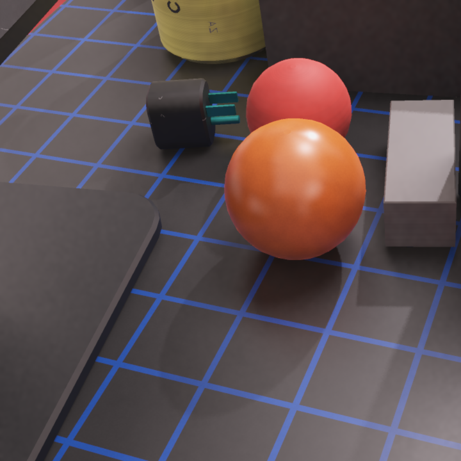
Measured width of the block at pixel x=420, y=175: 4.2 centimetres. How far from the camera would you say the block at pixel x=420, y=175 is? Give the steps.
Actual span ≈ 4.2 cm (your figure)
Endpoints: (385, 173), (455, 173)
Apparent span = 455 − 385 = 70 px
Focal length ≈ 860 px
Depth = focal length × actual span / apparent span = 860 × 4.2 / 70 = 51.6 cm
